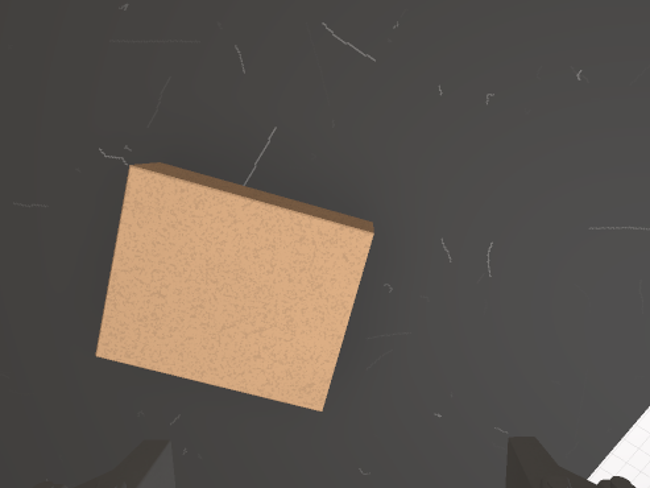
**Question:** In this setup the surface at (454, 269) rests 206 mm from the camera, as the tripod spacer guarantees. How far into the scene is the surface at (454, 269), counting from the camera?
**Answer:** Along the camera's viewing axis, the surface at (454, 269) is 206 mm out.

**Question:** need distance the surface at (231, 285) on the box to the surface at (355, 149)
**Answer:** The vector from the surface at (231, 285) on the box to the surface at (355, 149) has a length of 75 mm.

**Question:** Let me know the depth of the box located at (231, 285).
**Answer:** Measured from the camera, the box located at (231, 285) is 187 mm away.

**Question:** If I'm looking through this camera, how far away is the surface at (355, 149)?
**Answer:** The depth of the surface at (355, 149) is 199 mm.

